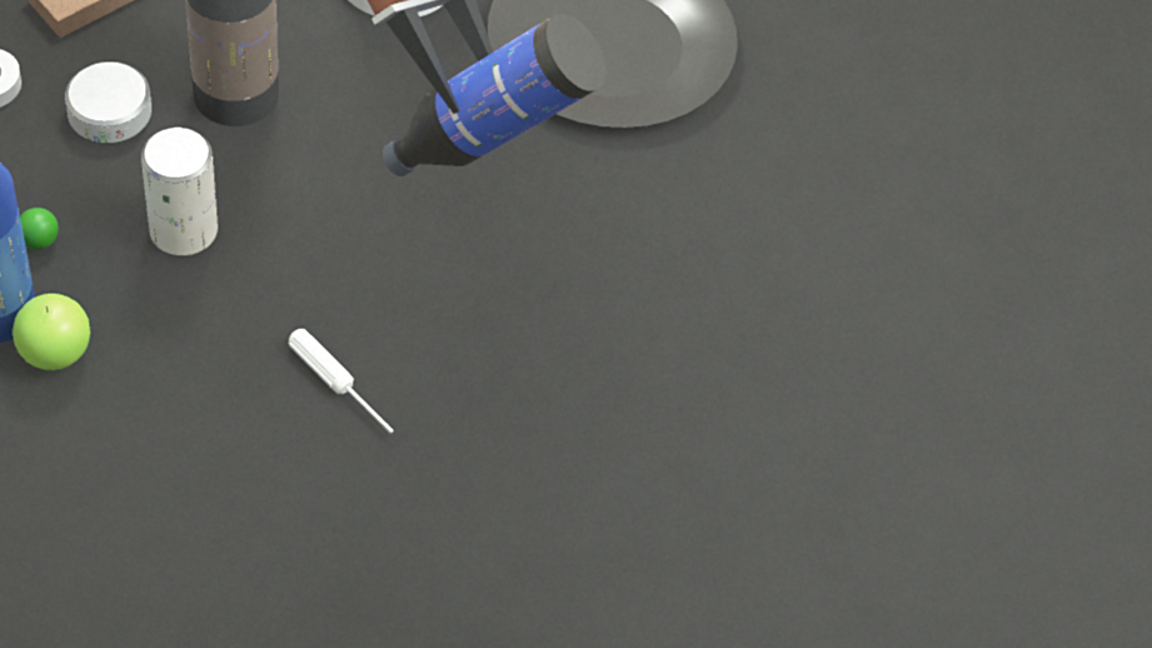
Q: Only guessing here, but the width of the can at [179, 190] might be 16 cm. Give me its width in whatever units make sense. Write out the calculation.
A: Depth ≈ 202.6 cm
Opposite edges: (145, 194), (214, 189)
Size in pixels = sqrt((214 - 145)^2 + (194 - 189)^2) = 69 px
Focal length ≈ 2160 px
Physical size = depth * size in pixels / focal length = 202.6 * 69 / 2160 = 6.5 cm
